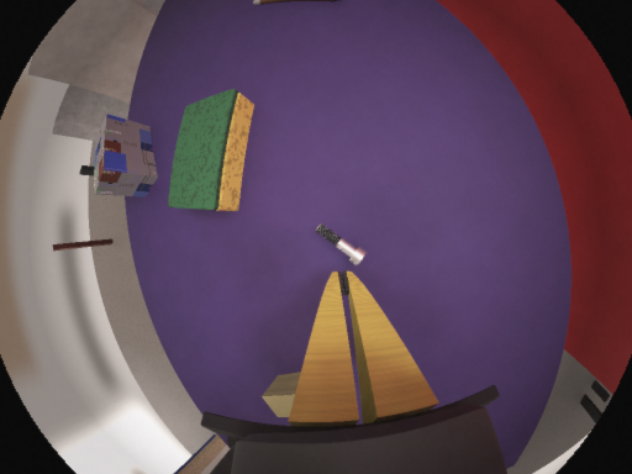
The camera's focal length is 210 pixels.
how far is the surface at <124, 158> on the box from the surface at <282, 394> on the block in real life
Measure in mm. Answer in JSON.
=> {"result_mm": 307}
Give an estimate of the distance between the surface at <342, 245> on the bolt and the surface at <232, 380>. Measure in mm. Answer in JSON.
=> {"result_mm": 215}
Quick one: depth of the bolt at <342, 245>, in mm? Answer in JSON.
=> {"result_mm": 140}
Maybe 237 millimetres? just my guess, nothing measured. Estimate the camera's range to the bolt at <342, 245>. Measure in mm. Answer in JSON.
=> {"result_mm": 140}
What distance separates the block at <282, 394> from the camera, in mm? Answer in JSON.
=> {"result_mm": 138}
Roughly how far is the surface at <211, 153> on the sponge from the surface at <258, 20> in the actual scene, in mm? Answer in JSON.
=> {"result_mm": 216}
